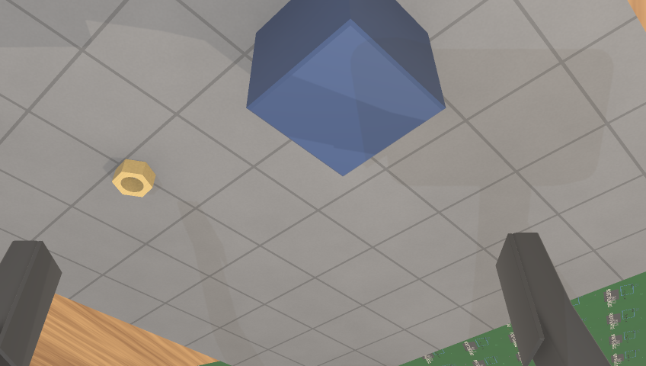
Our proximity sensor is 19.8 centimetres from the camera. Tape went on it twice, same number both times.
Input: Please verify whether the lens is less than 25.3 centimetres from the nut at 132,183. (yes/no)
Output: yes
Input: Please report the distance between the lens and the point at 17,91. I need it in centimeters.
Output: about 18.6 centimetres
